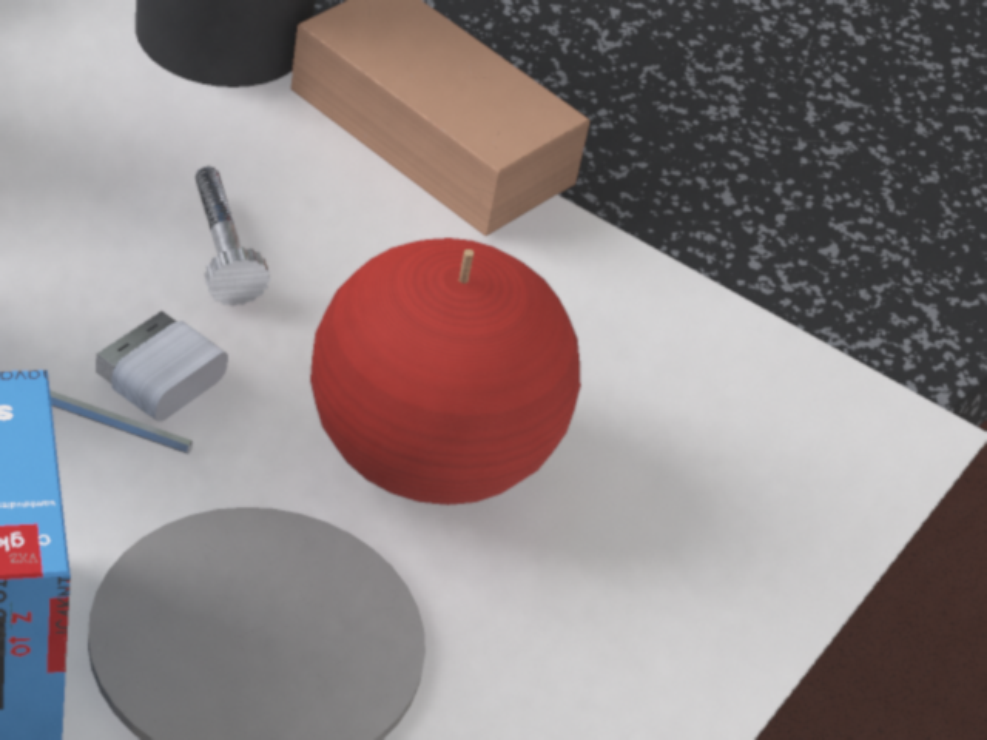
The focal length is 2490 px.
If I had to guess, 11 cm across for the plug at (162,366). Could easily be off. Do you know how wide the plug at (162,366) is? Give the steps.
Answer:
Depth: about 72.0 cm
Opposite edges: (121, 393), (202, 335)
Apparent size = sqrt((202 - 121)^2 + (393 - 335)^2) = 100 px
Actual size = depth * apparent size / focal length = 72.0 * 100 / 2490 = 2.9 cm
